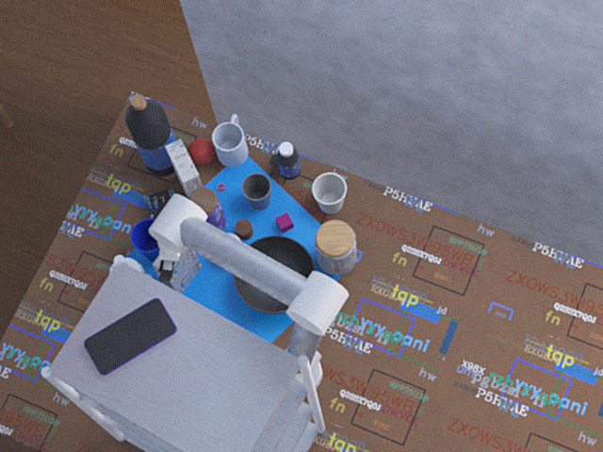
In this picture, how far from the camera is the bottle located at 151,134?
Roughly 8.5 feet
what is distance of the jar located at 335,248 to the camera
Roughly 8.4 feet
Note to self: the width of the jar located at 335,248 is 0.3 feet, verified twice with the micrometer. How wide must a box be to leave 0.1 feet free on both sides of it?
0.5 feet
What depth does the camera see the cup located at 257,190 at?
Roughly 9.4 feet
